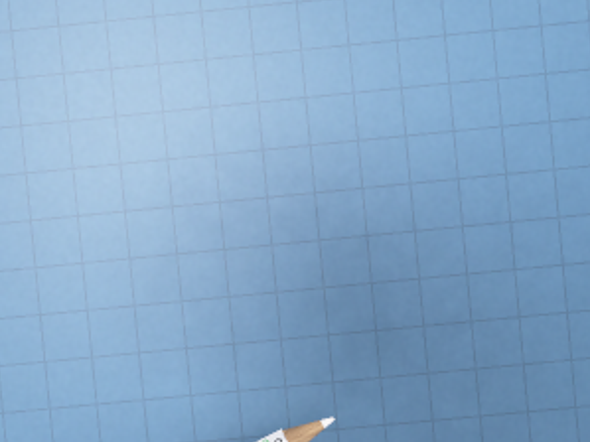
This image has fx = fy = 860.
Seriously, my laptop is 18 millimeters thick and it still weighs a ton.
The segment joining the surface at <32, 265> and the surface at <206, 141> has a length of 52 millimeters.
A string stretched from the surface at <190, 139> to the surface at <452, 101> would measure 64 millimeters.
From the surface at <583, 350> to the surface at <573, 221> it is 31 millimeters.
